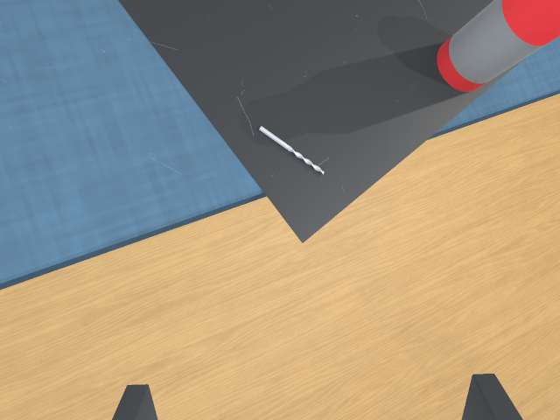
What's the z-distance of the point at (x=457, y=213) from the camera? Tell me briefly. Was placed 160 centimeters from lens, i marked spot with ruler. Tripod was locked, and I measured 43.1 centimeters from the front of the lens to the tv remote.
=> 160 centimeters.
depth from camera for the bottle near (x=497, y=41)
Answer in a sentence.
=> It's 33.7 centimeters away.
